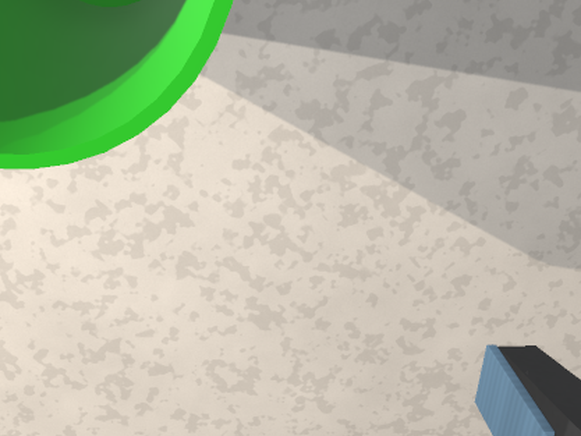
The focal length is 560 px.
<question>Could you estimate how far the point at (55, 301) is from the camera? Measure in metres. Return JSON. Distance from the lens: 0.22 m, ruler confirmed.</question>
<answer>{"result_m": 0.22}</answer>
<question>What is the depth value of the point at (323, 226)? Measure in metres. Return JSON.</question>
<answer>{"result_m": 0.218}</answer>
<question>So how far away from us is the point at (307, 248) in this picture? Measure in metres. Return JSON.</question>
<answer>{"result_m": 0.222}</answer>
